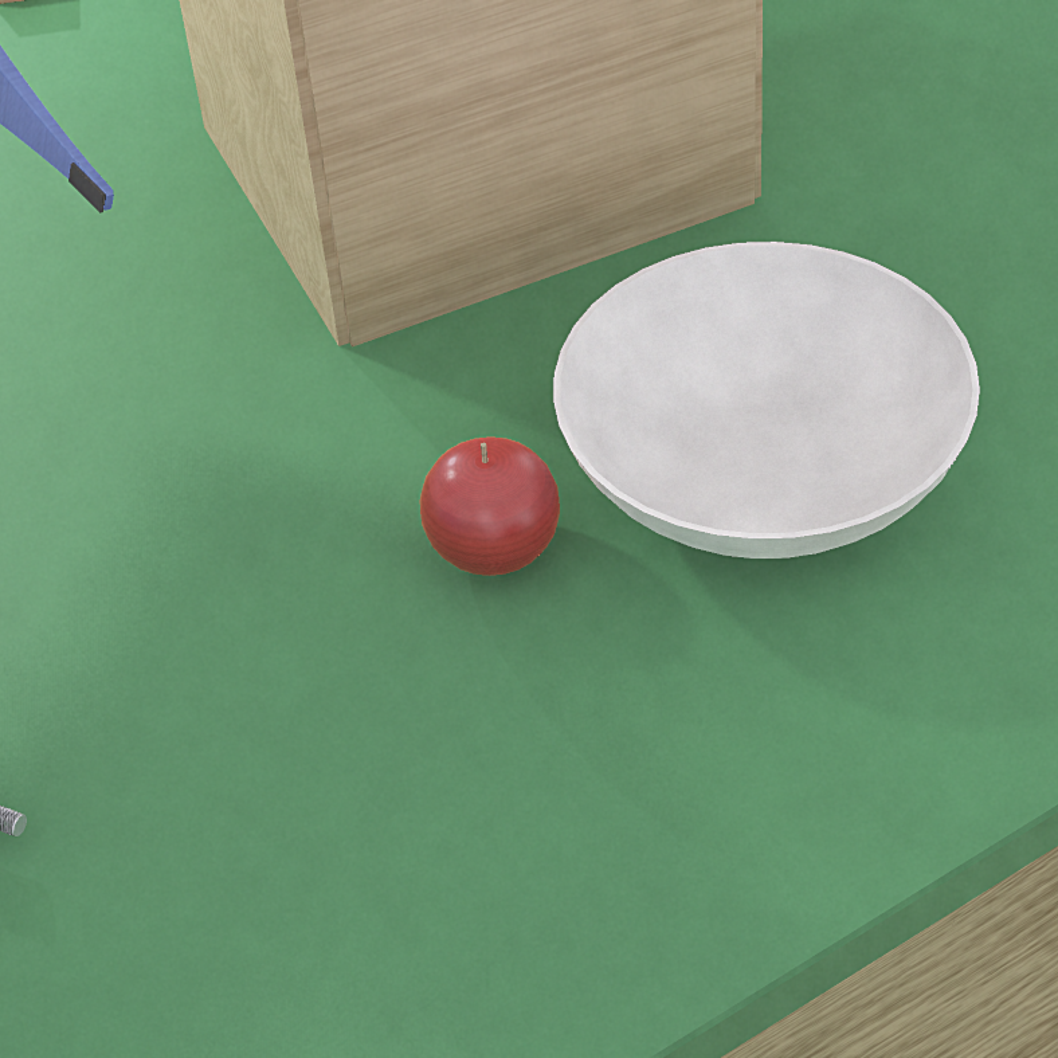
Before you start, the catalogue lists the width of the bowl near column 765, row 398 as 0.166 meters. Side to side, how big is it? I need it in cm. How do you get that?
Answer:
Real size ≈ 16.6 cm (from the question)
No estimate is needed, so the answer is 16.6 cm.
